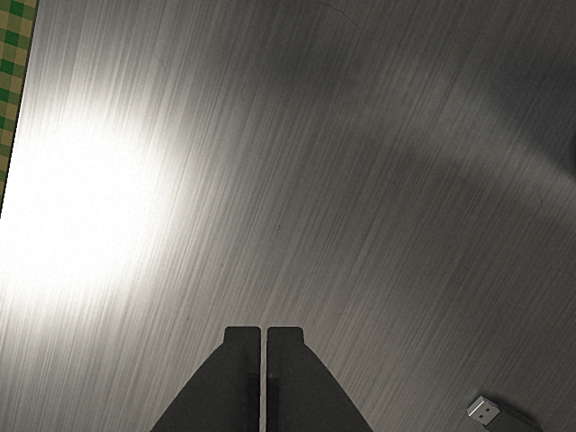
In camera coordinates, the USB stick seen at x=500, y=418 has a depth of 12 inches.
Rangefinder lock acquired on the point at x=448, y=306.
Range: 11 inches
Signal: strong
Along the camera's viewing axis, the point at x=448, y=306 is 11 inches out.
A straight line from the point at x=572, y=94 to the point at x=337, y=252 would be 5 inches long.
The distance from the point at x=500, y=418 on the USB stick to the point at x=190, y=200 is 8 inches.
